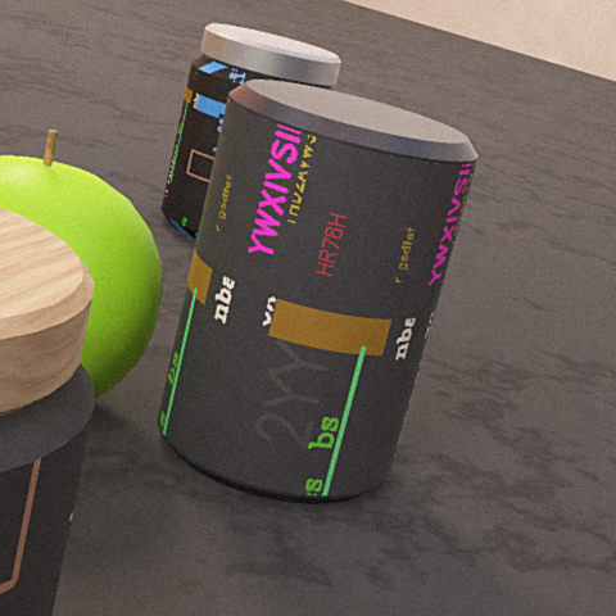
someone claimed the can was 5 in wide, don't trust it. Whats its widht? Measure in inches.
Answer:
2.8 in
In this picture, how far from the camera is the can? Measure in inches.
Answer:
13 in
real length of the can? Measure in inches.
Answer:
4.8 in
